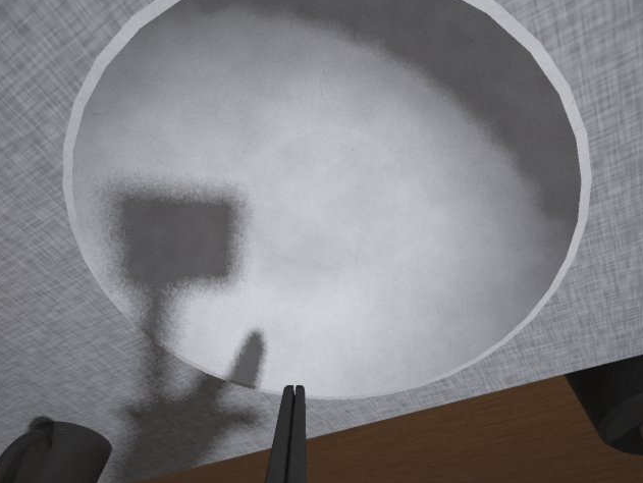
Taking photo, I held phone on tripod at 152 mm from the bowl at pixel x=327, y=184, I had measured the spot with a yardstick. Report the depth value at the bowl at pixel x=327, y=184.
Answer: 152 mm
